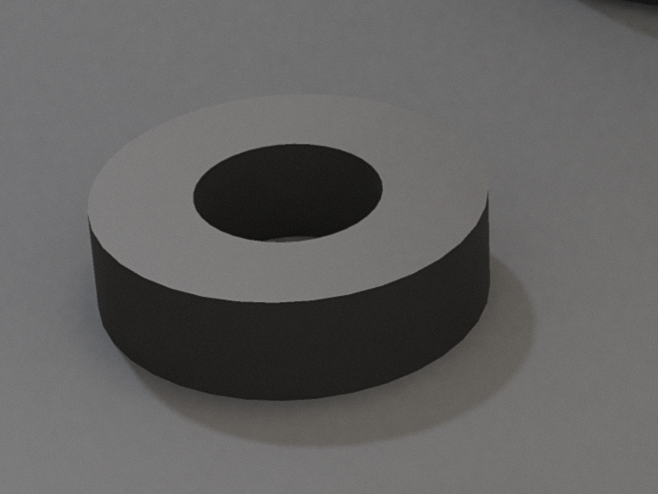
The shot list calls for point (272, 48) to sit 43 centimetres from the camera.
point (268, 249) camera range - 43 centimetres
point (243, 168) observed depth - 46 centimetres
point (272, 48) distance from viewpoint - 53 centimetres
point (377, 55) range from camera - 53 centimetres
